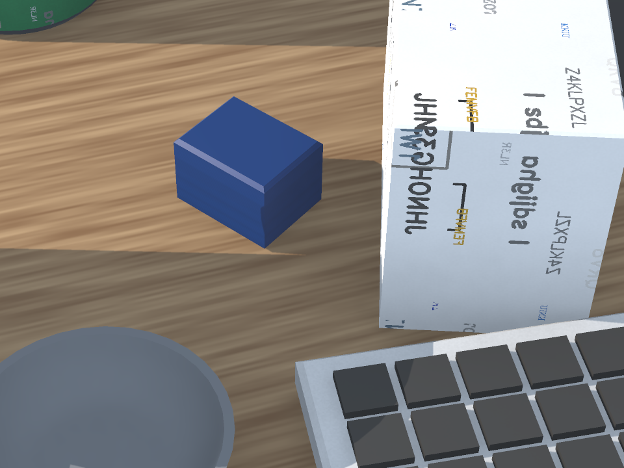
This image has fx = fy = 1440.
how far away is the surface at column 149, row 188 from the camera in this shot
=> 50.7 centimeters
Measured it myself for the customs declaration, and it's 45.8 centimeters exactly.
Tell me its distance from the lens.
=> 45.8 centimeters
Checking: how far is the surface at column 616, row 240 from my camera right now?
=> 44.5 centimeters
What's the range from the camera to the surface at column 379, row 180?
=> 46.2 centimeters
